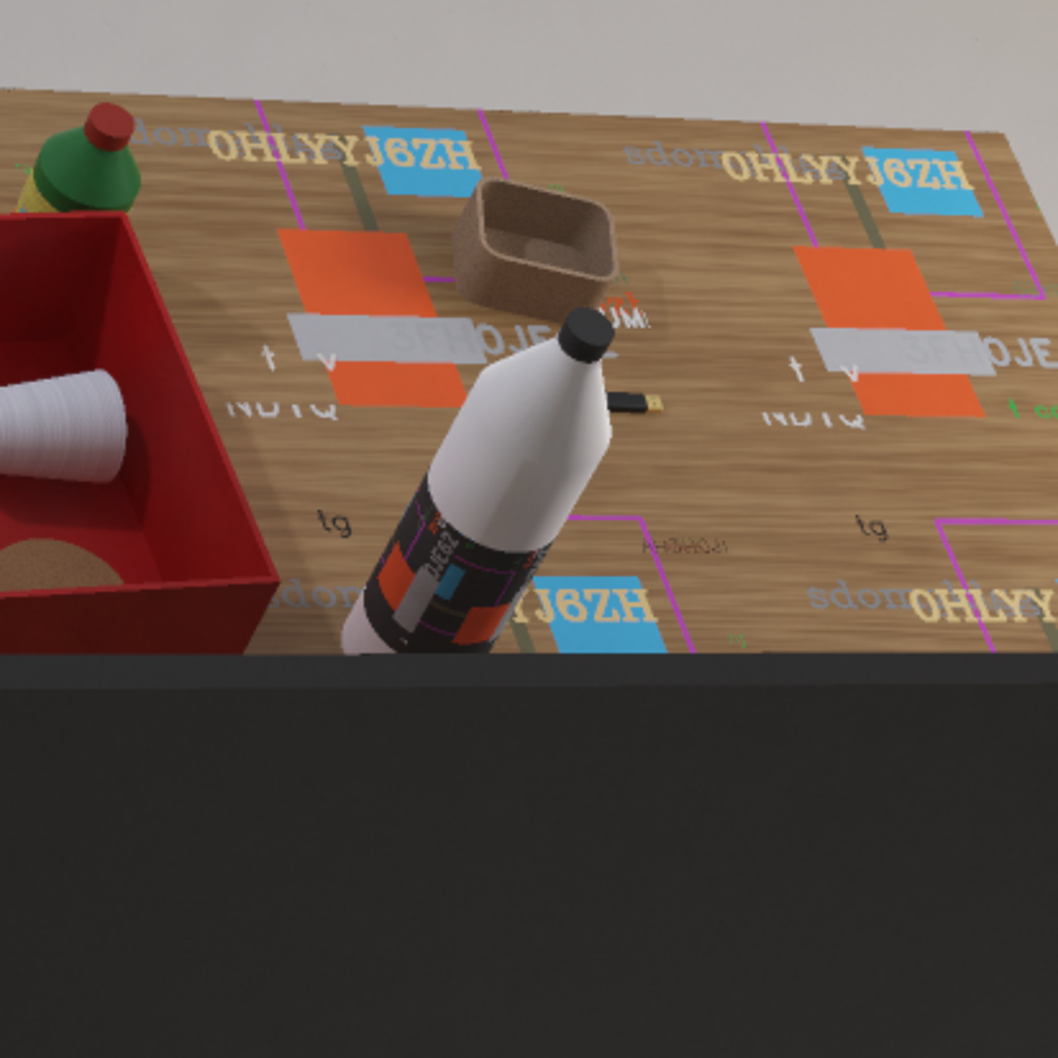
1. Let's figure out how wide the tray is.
0.11 meters
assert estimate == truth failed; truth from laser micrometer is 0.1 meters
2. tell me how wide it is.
0.1 meters
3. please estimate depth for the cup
2.9 meters
